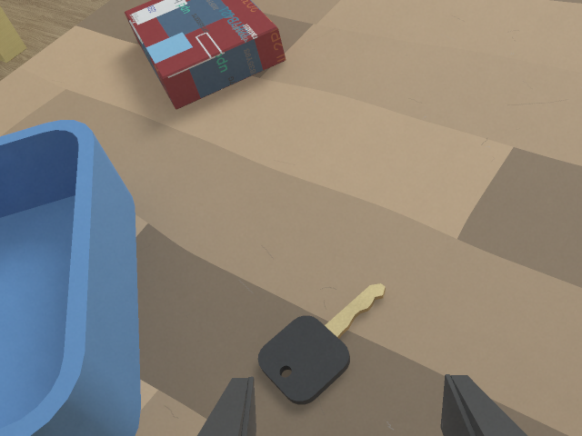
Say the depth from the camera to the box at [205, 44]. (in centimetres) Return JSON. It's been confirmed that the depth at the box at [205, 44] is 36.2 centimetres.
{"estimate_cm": 36.2}
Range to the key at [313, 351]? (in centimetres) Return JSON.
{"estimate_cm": 23.2}
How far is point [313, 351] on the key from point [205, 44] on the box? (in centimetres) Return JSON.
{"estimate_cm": 22}
